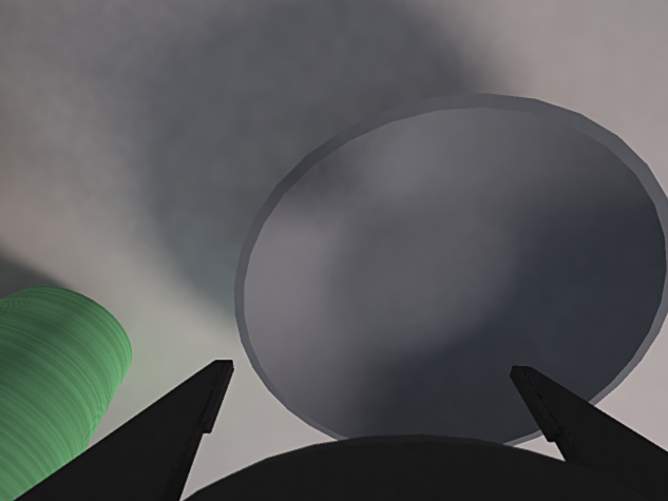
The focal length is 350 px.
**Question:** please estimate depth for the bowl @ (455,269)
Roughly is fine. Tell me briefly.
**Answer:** In camera coordinates, the bowl @ (455,269) has a depth of 12 cm.

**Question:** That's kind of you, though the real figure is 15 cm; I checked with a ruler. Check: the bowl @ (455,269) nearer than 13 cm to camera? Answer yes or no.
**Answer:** No

